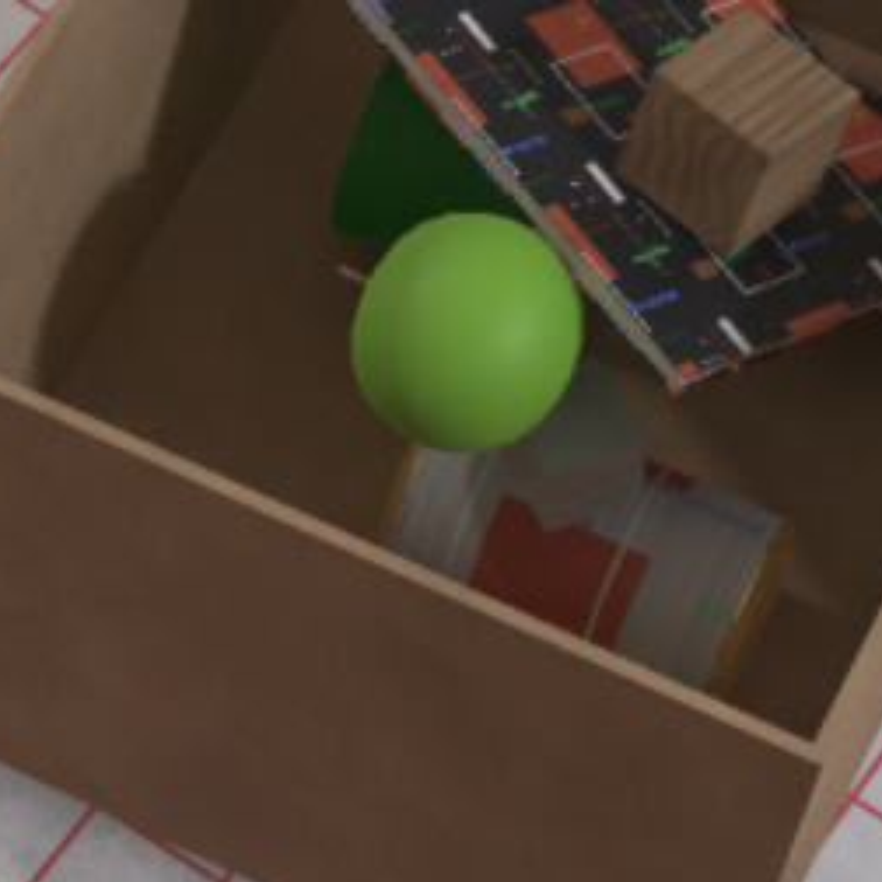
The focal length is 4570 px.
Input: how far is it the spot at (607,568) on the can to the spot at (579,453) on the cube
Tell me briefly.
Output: Close to 0.05 meters.
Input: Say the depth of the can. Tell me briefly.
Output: Roughly 1.45 meters.
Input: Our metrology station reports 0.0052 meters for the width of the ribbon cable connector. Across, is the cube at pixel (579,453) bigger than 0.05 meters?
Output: no
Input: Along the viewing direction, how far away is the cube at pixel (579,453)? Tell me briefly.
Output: 1.42 meters, roughly.
